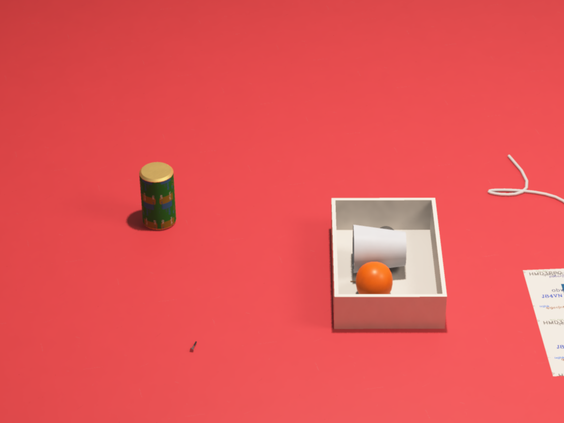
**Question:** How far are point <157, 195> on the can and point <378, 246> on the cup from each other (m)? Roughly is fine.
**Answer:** 0.4 meters

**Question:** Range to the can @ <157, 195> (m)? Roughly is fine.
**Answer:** 3.1 meters

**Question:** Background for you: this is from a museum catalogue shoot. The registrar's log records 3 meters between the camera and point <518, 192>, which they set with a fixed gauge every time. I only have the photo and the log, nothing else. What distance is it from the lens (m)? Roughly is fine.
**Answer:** 3 meters

